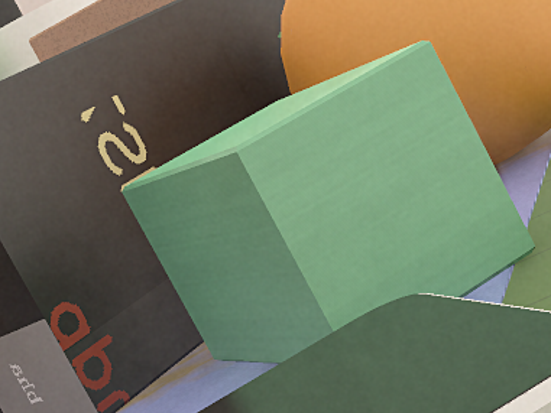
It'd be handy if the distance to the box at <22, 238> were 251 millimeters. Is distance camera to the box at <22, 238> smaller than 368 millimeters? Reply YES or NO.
YES

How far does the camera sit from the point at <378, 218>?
223 millimeters

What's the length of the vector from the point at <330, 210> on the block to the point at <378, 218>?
8 millimeters

